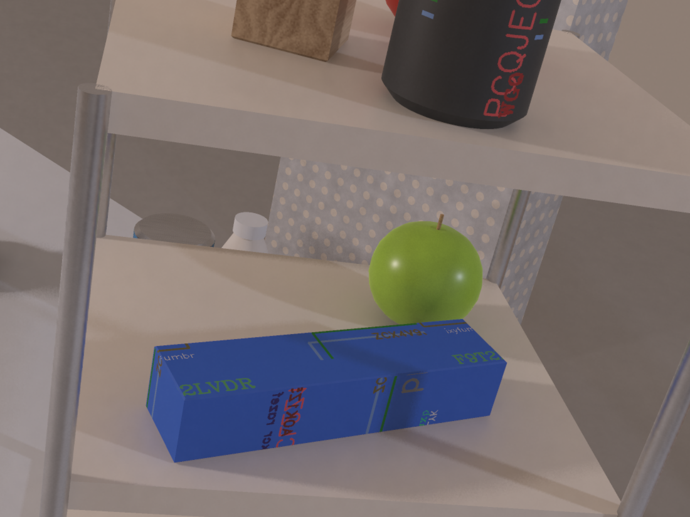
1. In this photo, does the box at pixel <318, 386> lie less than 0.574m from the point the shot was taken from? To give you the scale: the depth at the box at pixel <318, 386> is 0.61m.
no
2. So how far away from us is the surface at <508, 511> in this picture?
0.616m
